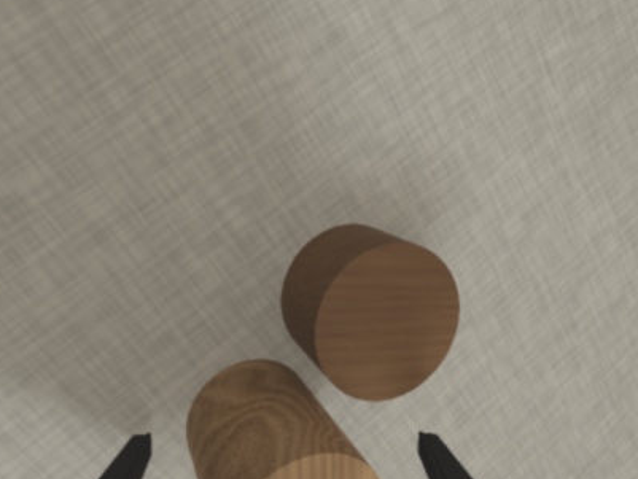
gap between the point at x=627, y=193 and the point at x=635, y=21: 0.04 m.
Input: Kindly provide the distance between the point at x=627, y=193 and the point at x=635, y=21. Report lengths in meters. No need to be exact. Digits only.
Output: 0.04
